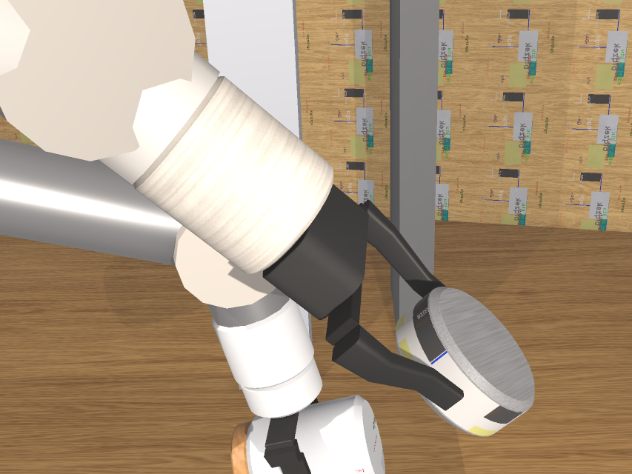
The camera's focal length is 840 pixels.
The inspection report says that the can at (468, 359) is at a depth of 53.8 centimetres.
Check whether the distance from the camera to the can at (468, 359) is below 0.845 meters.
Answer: Yes
